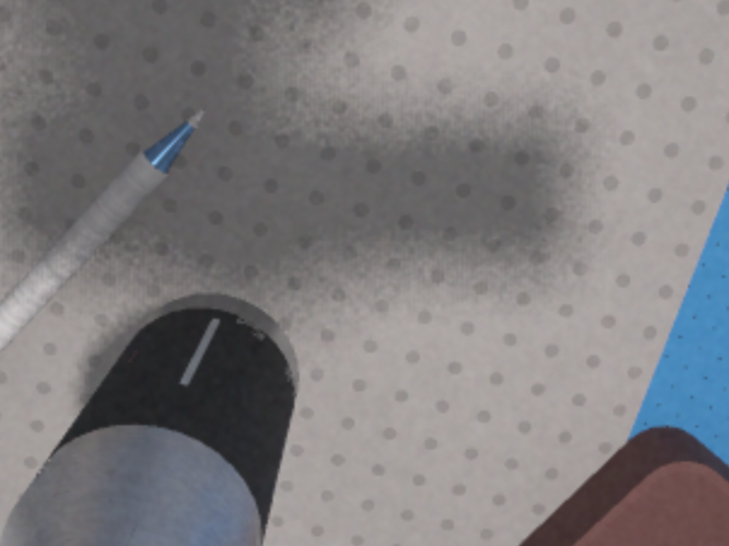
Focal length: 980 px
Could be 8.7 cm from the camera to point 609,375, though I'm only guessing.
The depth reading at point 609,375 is 33.4 cm.
